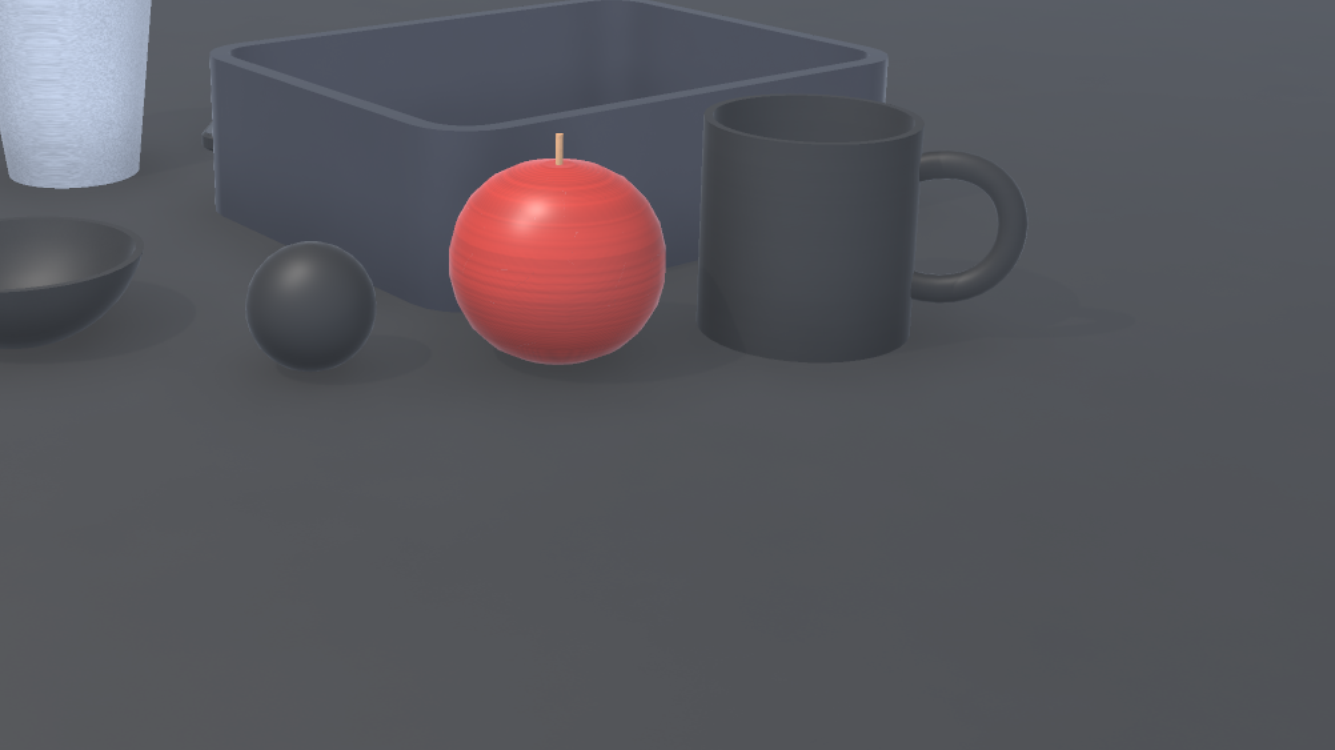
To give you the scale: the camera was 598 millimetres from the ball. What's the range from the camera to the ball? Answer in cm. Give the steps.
Distance ≈ 59.8 cm, as given
No estimate is needed, so the answer is 59.8 cm.
